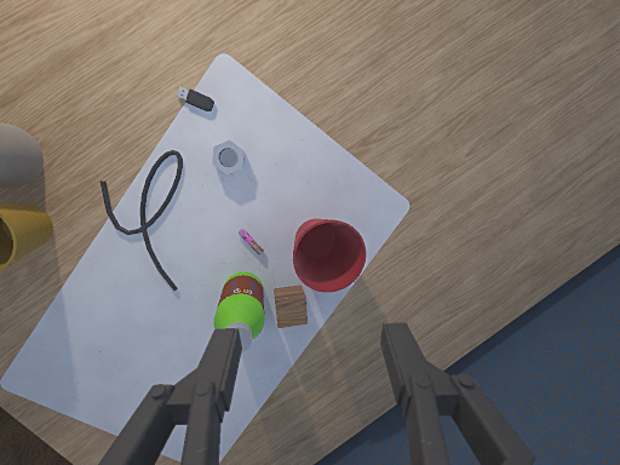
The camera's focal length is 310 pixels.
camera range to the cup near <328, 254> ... 45.8cm
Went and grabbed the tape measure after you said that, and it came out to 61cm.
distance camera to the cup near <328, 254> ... 61cm
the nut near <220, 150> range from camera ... 52.3cm
